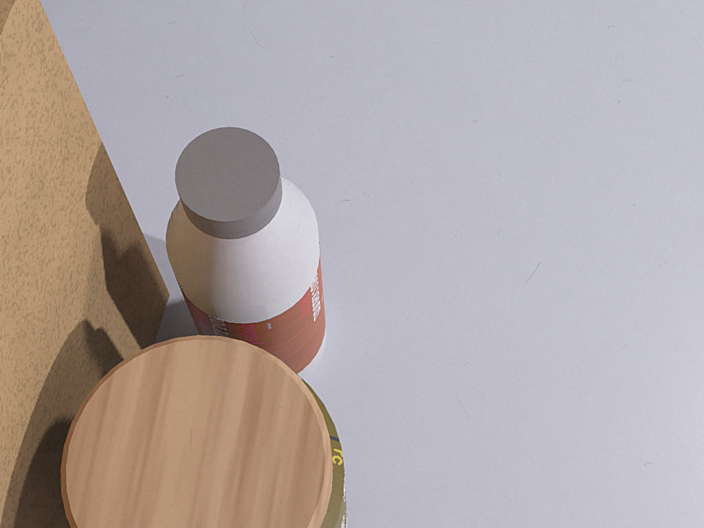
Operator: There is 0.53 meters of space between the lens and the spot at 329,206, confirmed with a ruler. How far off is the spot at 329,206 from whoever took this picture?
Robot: 0.53 meters.
